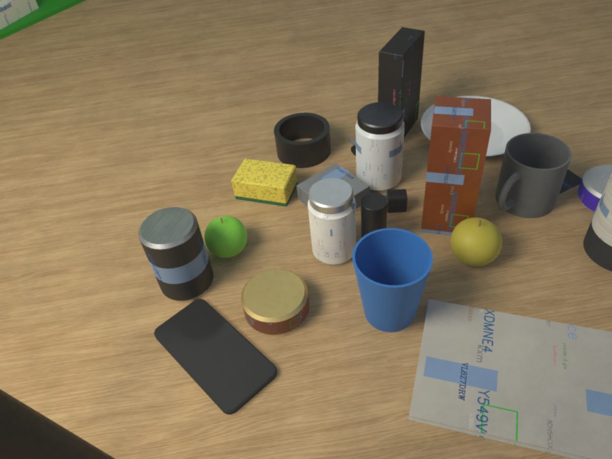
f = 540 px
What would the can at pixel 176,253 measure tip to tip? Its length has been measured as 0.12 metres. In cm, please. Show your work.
Actual span = 12.0 cm (your figure)
Answer: 12.0 cm
